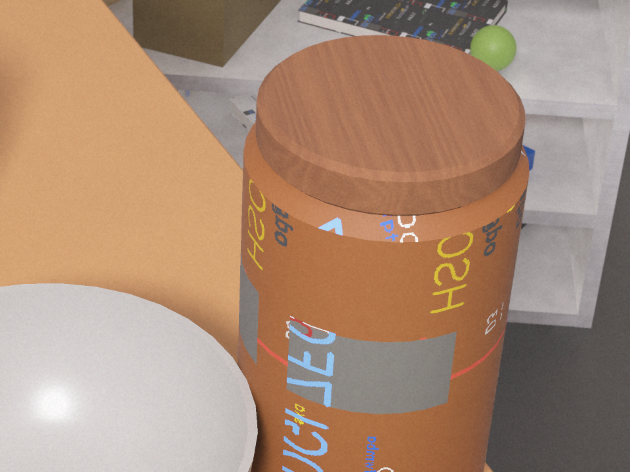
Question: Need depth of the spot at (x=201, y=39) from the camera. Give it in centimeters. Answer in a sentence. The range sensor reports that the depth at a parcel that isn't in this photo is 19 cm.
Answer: The z-distance from the camera to the spot at (x=201, y=39) is 166.8 cm.

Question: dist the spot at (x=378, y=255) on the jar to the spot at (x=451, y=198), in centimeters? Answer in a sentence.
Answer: Measured point to point, the spot at (x=378, y=255) on the jar and the spot at (x=451, y=198) are 2.6 cm apart.

